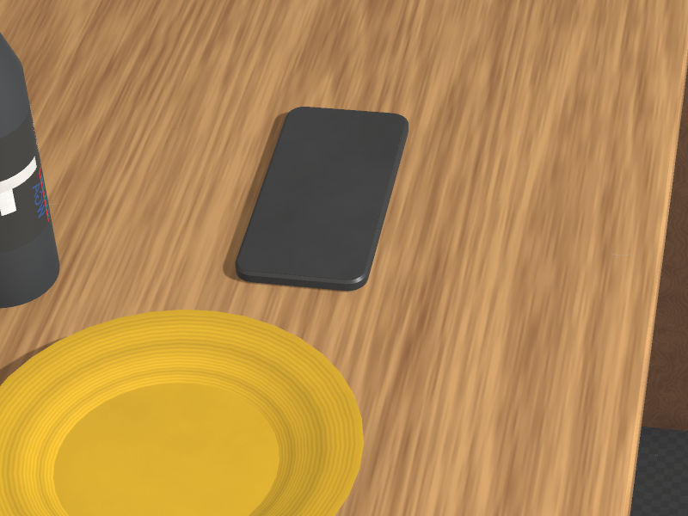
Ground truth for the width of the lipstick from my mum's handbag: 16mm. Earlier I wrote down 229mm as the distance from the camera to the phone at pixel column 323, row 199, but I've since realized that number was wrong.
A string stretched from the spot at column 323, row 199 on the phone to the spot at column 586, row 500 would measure 269mm.
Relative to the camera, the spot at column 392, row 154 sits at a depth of 1246mm.
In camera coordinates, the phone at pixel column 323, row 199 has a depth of 1217mm.
